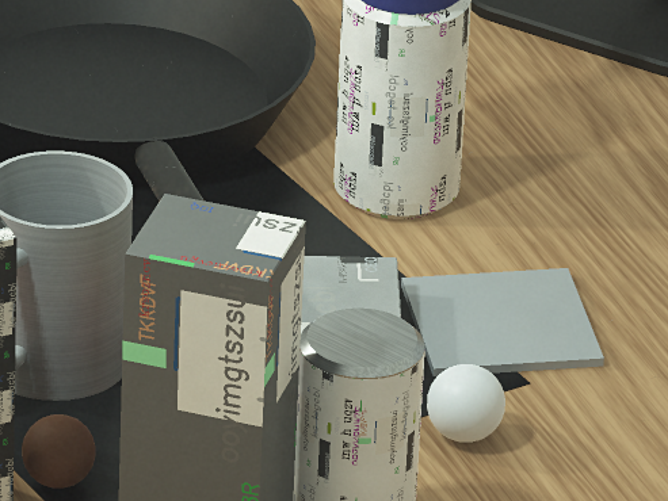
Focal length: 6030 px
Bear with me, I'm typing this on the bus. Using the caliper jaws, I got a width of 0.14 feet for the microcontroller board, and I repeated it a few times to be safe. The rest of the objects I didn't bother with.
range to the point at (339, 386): 10.3 feet
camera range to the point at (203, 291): 10.1 feet
